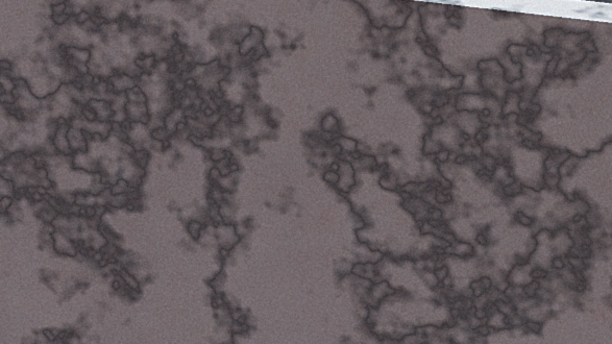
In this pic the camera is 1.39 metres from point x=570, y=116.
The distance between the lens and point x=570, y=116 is 1.39 metres.
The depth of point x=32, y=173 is 1.47 metres.
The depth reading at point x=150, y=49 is 1.43 metres.
